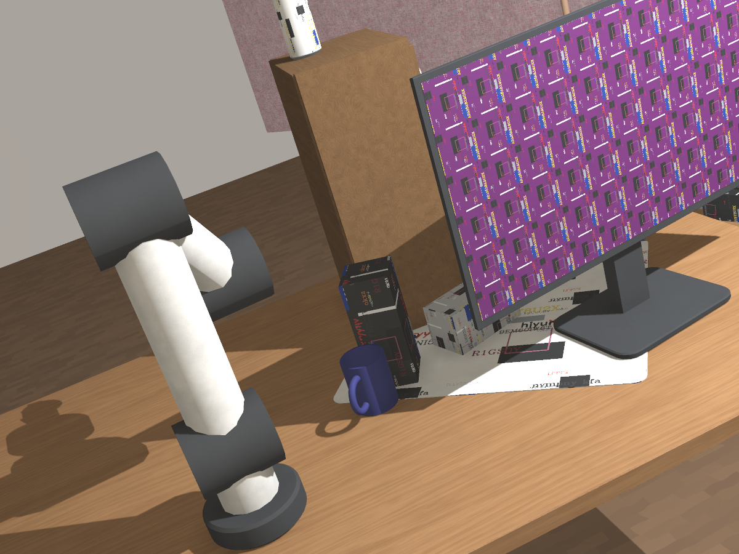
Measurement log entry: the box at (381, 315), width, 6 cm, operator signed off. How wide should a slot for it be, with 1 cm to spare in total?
7 cm

